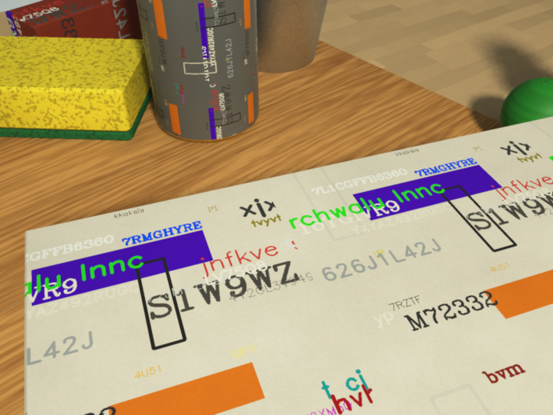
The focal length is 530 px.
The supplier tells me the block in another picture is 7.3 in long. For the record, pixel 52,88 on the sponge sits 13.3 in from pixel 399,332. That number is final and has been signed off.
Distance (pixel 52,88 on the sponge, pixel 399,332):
13.3 in
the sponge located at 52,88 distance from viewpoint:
16.3 in
